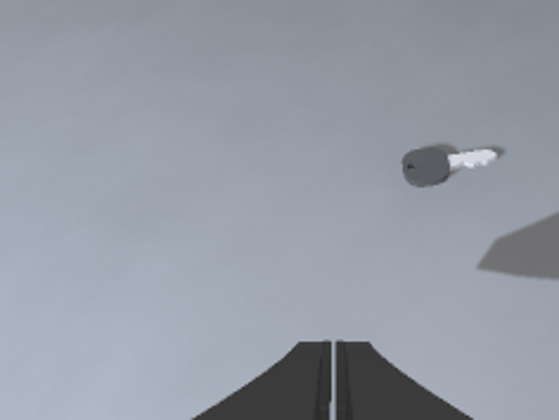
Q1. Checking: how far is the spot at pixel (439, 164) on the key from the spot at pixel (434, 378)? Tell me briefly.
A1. Somewhere around 3.5 inches.

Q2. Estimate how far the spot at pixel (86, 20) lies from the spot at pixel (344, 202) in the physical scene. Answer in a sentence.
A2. My estimate is 11 inches.

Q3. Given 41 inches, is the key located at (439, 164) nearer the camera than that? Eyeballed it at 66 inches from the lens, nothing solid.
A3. Yes

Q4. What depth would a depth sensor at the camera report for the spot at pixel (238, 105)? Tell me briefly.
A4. Estimated at 10.5 inches.

